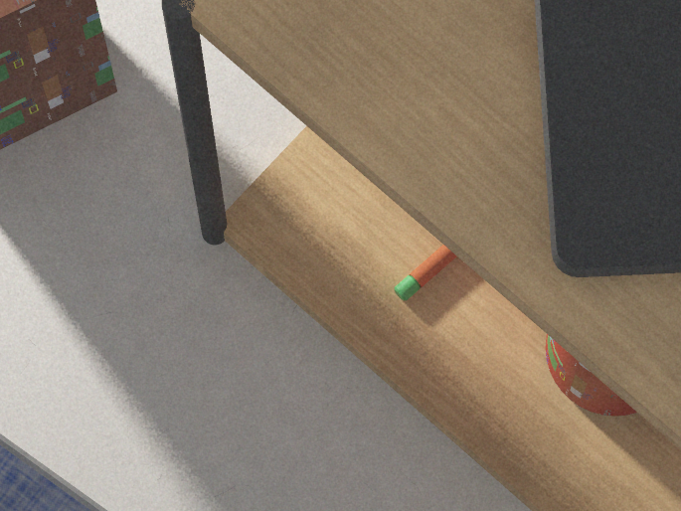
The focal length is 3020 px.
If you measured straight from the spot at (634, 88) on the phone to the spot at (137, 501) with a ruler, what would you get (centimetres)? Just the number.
41.4

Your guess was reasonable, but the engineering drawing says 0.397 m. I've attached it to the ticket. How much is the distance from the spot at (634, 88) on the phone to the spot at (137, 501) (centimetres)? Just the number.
39.7

